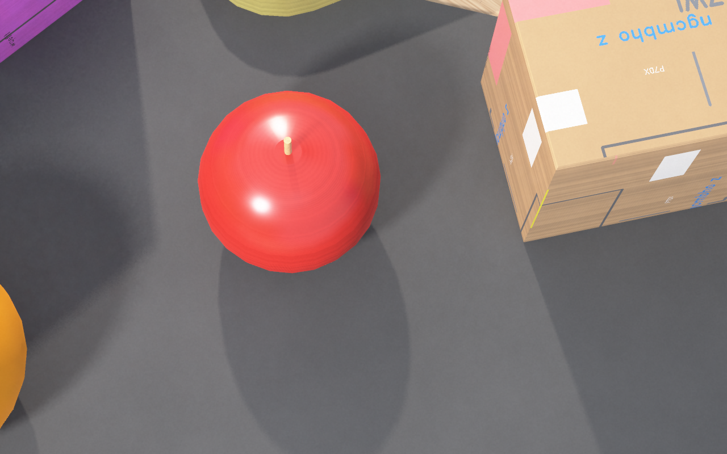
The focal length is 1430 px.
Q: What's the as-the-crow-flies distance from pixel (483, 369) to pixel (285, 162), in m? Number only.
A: 0.109
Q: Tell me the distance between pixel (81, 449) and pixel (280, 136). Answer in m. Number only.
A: 0.133
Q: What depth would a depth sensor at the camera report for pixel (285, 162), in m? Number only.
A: 0.478
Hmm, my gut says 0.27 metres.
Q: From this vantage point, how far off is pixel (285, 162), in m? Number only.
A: 0.478
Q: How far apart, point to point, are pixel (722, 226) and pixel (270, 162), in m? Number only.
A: 0.178
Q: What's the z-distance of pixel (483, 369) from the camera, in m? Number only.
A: 0.519
